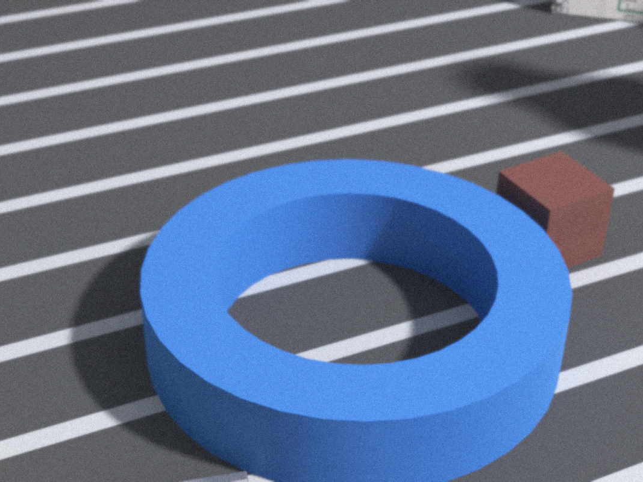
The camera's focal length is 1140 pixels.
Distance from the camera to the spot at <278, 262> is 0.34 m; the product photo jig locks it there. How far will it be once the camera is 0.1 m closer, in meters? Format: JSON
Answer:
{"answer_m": 0.24}
